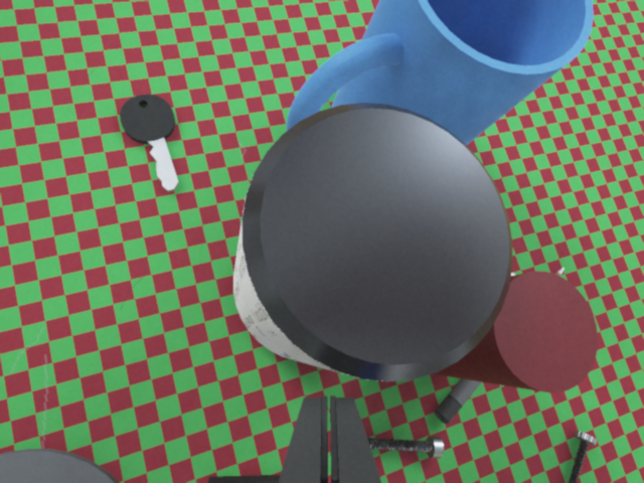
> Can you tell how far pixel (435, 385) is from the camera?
I'd say 214 millimeters.
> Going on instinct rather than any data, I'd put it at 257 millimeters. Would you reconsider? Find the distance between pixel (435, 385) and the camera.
About 214 millimeters from the camera.
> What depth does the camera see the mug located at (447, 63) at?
Close to 135 millimeters.
